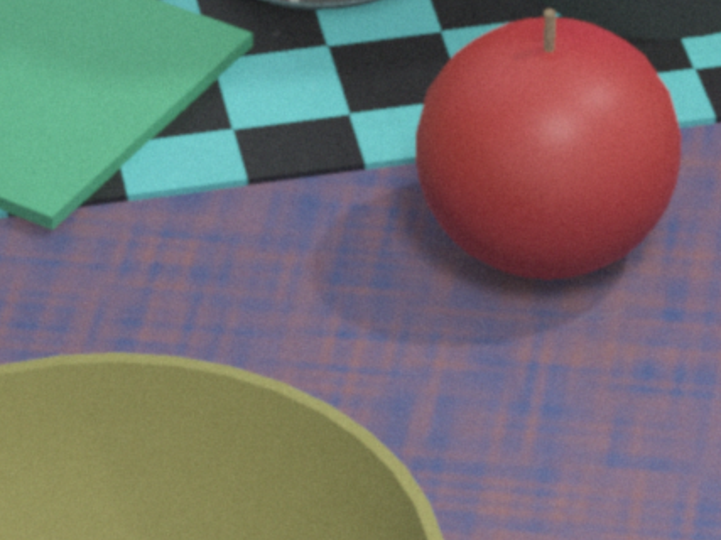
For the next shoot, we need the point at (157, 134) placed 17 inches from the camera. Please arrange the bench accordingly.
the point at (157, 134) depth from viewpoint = 40.7 inches
